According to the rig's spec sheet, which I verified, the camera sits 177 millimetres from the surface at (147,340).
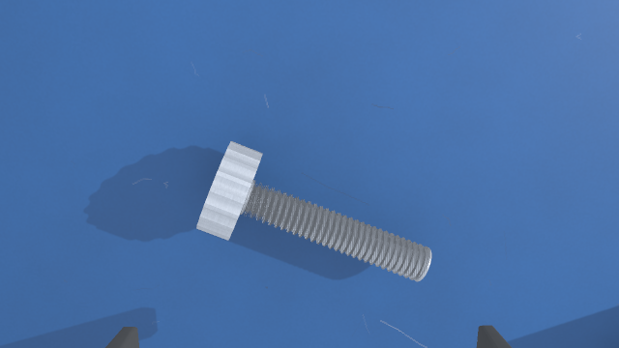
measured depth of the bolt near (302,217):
149 millimetres
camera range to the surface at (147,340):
177 millimetres
